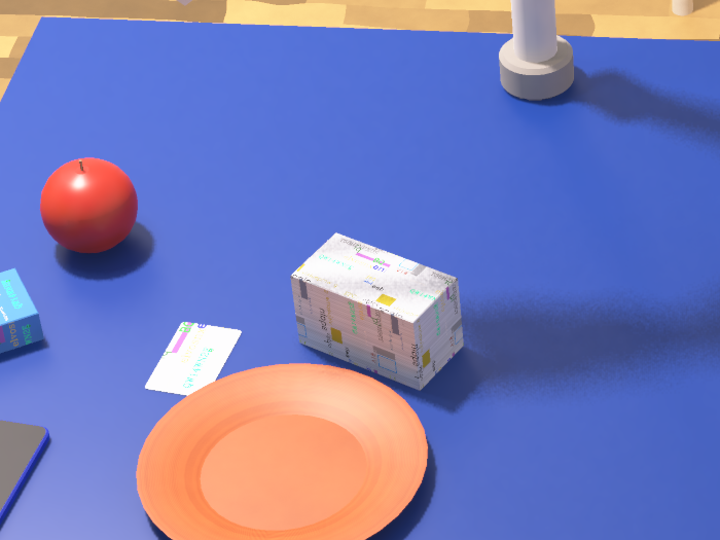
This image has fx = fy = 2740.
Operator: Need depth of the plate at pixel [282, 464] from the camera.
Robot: It's about 2.16m away.
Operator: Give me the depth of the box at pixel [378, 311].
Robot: Around 2.19m.
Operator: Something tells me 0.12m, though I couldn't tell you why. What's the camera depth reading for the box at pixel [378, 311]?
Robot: Roughly 2.19m from the viewpoint.
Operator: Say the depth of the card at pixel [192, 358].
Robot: It's about 2.27m away.
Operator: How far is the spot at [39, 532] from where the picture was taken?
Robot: Depth: 2.13m.
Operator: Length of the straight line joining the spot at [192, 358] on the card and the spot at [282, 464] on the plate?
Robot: Roughly 0.16m in a straight line.
